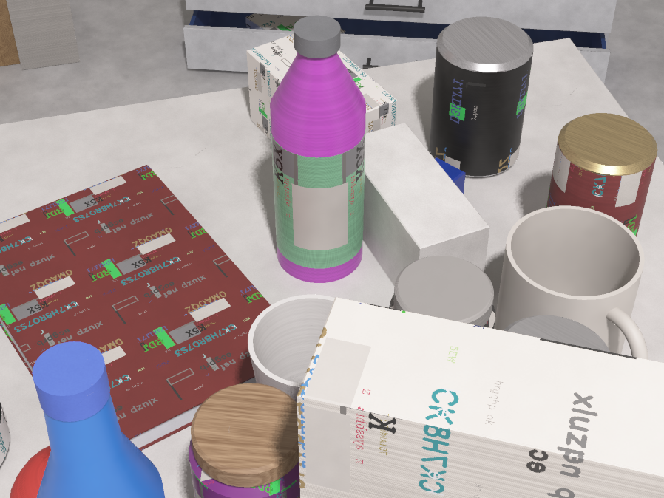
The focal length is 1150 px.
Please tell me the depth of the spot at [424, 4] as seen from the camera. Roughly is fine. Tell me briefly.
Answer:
220 centimeters, roughly.
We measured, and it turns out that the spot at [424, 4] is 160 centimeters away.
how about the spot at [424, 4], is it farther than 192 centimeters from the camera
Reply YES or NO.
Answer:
NO
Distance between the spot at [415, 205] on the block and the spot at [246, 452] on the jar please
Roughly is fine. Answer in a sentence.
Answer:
I get 20 centimeters.
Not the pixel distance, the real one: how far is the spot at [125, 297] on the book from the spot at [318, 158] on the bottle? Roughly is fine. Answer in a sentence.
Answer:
I get 13 centimeters.
